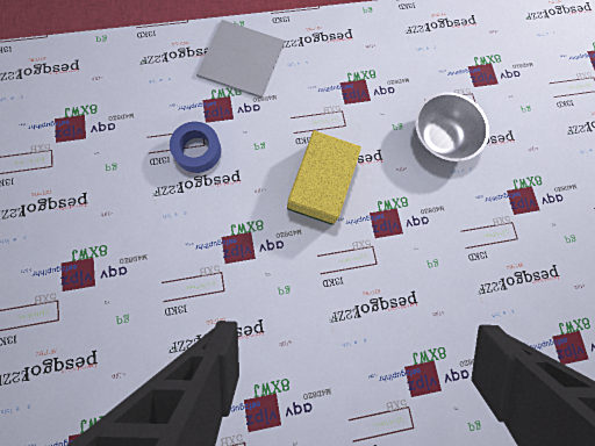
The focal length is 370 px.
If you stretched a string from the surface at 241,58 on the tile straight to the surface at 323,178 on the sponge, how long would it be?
Straight line: 18.9 cm.

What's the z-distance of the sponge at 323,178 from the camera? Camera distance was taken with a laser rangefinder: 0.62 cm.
It looks closer to 38.7 cm, so I'd double-check that 0.62 cm.

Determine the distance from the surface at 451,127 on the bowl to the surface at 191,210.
Approximately 32.1 cm.

